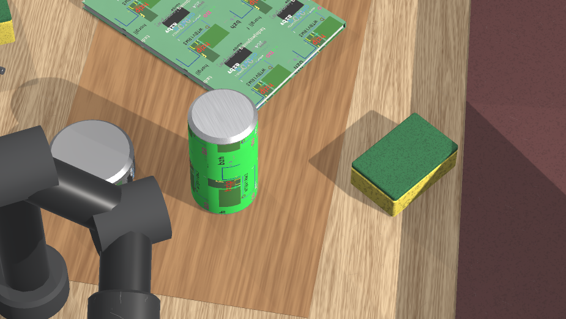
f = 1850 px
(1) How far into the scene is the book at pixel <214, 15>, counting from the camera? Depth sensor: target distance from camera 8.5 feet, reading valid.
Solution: 8.5 feet
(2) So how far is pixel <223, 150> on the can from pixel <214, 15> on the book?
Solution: about 1.2 feet
